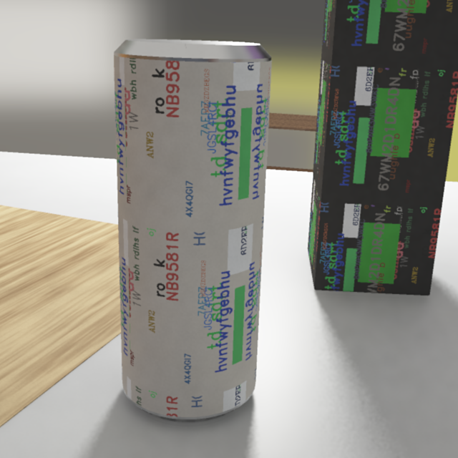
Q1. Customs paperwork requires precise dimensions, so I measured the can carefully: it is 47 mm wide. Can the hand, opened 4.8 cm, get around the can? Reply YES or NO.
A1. YES.

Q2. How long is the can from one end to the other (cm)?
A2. About 12.3 cm.

